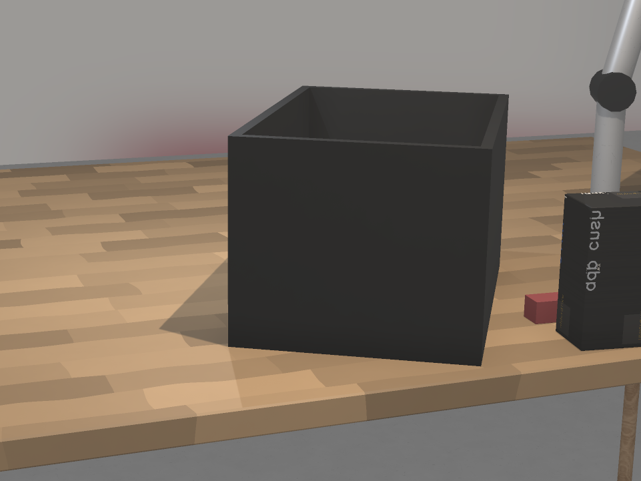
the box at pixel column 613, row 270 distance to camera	1.32 meters
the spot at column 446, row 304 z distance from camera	1.27 meters
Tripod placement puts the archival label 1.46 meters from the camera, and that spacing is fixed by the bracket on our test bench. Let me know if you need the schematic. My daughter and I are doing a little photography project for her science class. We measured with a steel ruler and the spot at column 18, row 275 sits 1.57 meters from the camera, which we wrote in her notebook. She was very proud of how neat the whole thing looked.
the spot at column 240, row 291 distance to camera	1.31 meters
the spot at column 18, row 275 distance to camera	1.57 meters
